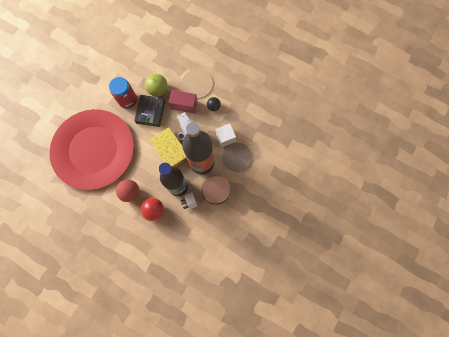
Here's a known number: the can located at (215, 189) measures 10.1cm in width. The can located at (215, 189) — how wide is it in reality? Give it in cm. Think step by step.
True span ~ 10.1 cm (your figure)
Answer: 10.1 cm
